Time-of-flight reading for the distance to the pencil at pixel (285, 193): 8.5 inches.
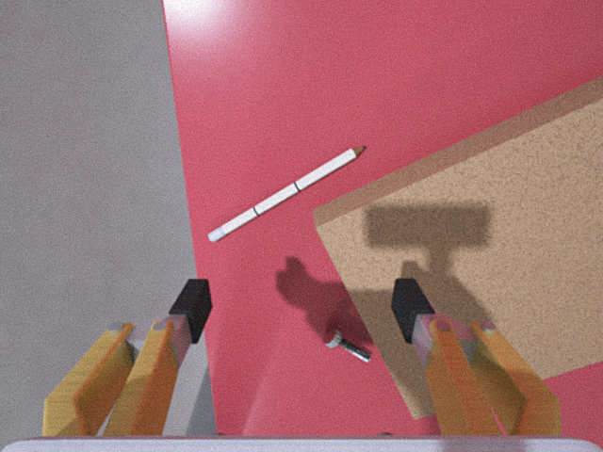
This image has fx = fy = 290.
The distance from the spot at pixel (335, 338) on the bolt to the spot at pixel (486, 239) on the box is 5.7 inches.
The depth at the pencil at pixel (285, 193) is 8.5 inches.
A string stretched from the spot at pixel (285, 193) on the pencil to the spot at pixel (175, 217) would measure 28.2 inches.
